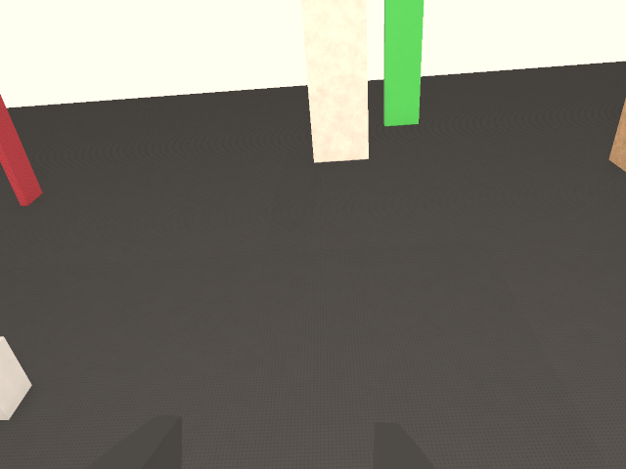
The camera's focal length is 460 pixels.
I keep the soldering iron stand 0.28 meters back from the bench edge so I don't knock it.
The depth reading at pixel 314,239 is 1.96 meters.
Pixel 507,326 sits 1.44 meters from the camera.
